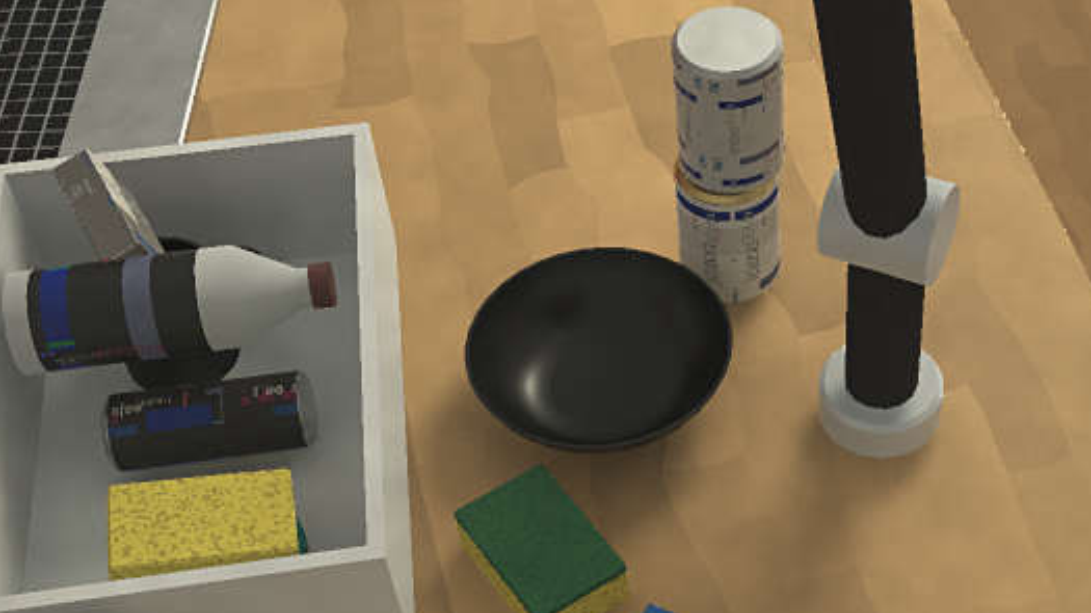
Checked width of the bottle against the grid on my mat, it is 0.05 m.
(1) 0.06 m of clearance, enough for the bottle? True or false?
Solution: true
